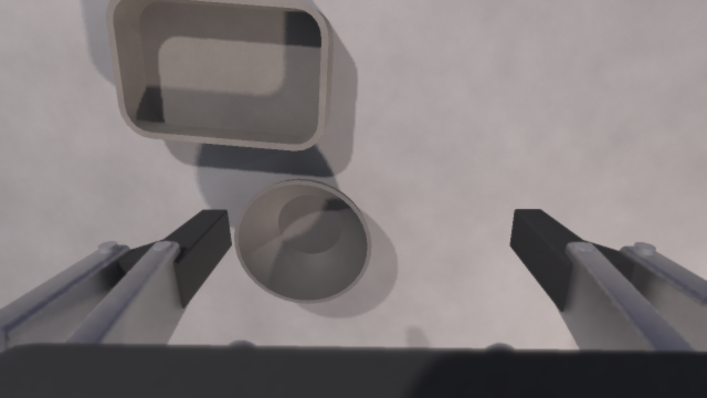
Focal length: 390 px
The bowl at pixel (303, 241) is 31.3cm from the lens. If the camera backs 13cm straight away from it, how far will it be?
44.3cm
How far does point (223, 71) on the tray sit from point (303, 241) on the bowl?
14cm
